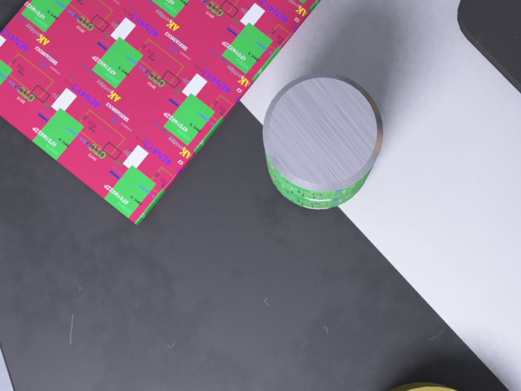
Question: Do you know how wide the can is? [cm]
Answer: 7.3 cm

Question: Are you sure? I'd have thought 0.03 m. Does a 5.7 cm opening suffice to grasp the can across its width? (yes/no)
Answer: no

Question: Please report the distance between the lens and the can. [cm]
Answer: 63.4 cm

